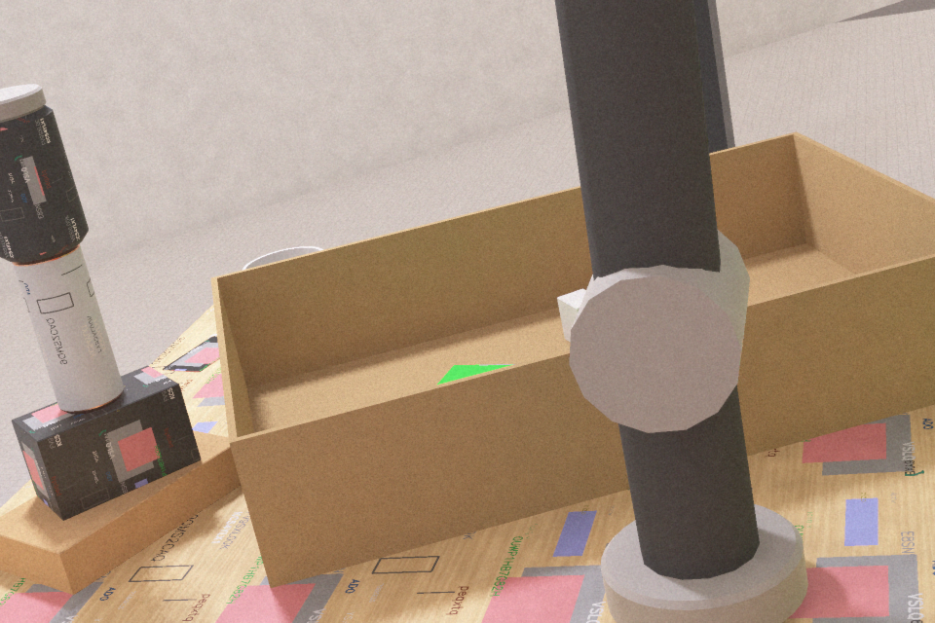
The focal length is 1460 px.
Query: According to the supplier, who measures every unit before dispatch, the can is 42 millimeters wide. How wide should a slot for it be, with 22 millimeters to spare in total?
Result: 64 millimeters
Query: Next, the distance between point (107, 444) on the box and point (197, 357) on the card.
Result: 317 millimeters
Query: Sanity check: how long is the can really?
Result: 104 millimeters
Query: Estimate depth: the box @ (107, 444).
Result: 940 millimeters
